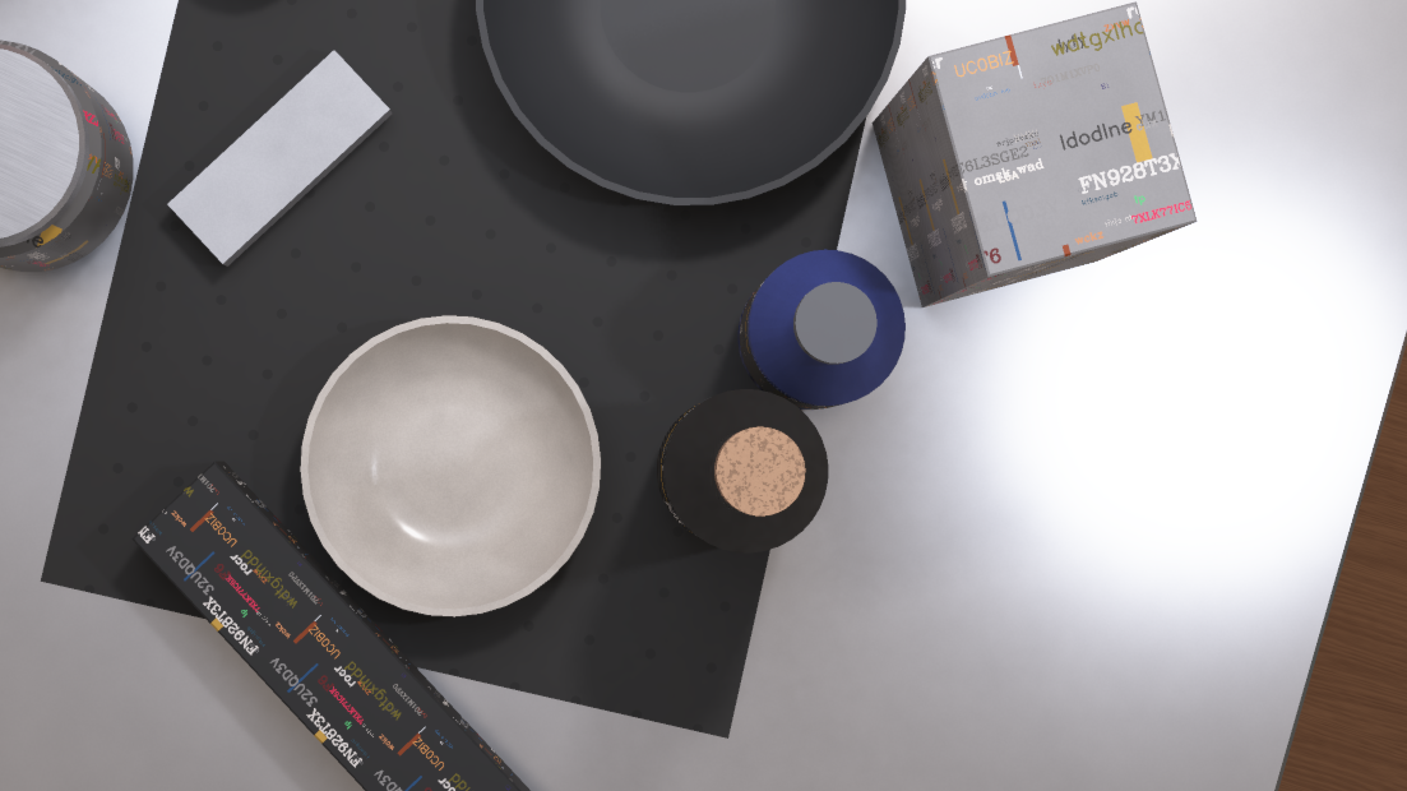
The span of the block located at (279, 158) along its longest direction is 0.09 m.
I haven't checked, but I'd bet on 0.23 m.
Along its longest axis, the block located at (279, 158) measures 0.09 m.
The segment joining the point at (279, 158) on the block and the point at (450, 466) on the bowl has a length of 0.14 m.
